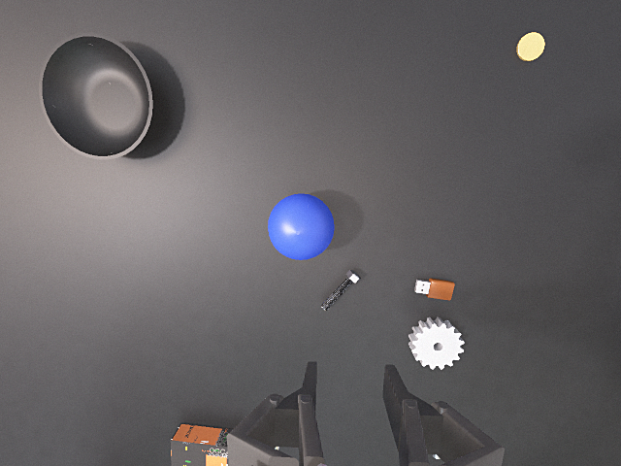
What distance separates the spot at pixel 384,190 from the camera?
25.3 centimetres
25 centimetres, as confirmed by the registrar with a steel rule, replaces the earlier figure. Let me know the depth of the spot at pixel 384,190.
25 centimetres
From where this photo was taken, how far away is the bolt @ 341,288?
26.1 centimetres
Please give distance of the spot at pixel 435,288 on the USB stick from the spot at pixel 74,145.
34.8 centimetres
